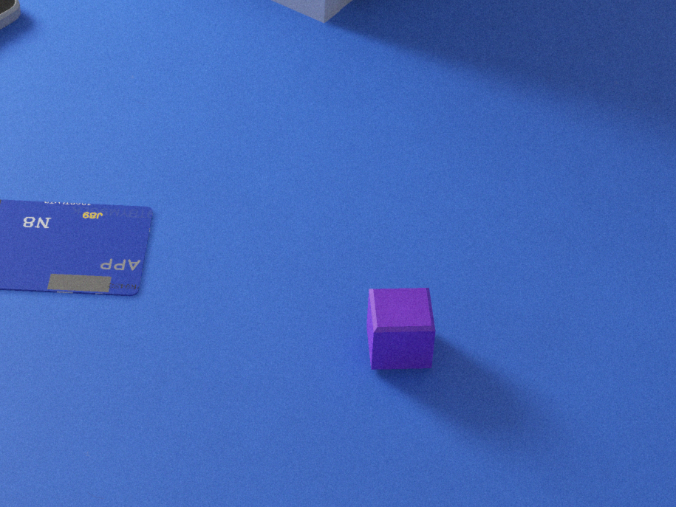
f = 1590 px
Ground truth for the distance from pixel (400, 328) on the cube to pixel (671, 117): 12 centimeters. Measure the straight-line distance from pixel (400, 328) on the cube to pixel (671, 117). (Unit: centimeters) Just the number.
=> 12
